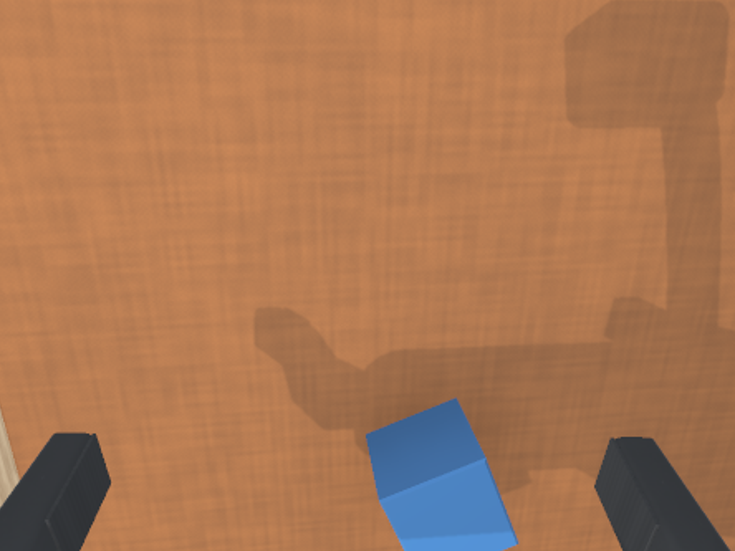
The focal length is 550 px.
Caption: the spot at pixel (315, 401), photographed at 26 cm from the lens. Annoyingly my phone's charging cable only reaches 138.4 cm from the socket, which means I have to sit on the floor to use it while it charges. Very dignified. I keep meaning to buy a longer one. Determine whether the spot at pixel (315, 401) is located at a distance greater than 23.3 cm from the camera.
Yes.
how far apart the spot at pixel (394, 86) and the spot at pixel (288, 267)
8.5 cm.
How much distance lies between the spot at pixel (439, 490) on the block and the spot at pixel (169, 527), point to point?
14.2 cm.
